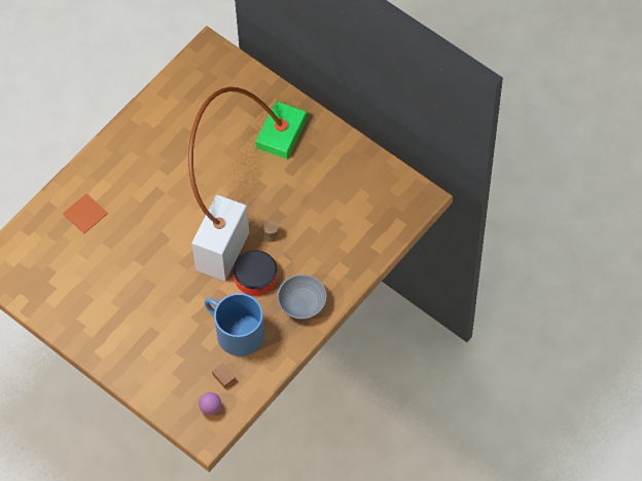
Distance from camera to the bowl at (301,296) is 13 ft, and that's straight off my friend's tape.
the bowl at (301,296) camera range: 13 ft
